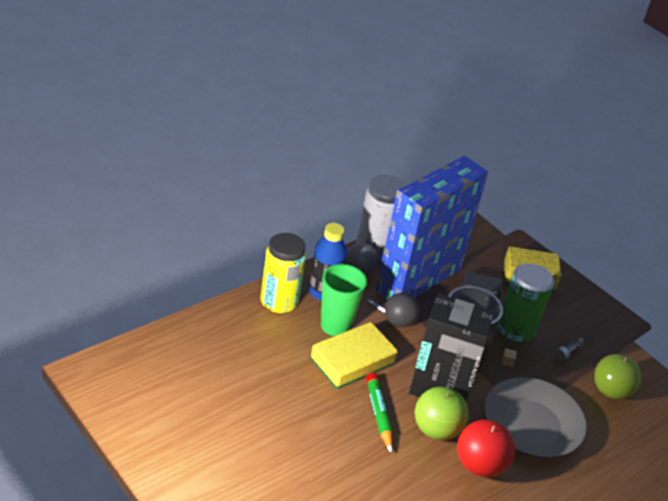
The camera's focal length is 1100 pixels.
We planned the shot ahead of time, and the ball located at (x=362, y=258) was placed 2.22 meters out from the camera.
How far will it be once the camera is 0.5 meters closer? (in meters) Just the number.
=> 1.72
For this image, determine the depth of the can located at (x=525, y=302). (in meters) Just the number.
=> 2.11
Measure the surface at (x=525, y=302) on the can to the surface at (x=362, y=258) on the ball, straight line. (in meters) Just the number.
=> 0.34
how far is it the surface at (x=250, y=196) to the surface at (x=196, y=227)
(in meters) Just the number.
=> 0.26
